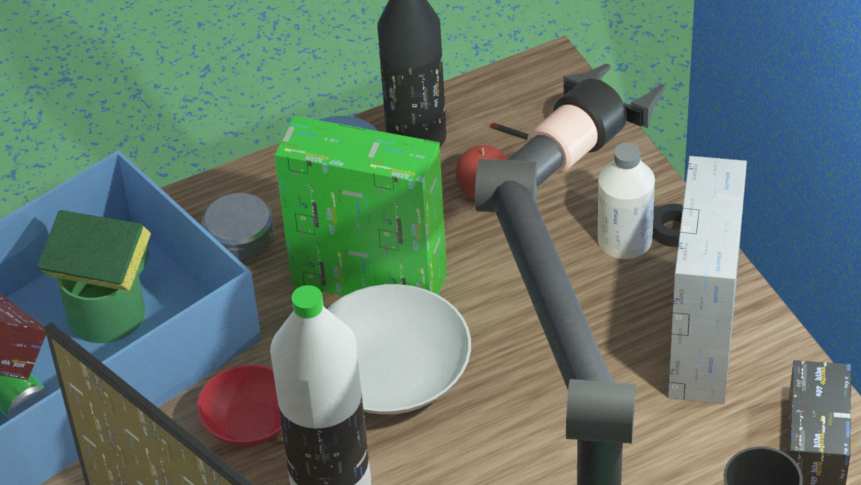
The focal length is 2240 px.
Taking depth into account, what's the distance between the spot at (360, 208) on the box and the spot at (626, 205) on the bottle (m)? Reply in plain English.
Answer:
Roughly 0.32 metres.
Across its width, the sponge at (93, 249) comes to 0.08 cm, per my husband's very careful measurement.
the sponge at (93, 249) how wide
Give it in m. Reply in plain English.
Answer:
About 0.08 metres, going by the photo. Is 0.08 cm a typo?
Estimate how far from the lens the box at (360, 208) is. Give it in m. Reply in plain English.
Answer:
The box at (360, 208) sits about 2.52 metres away.
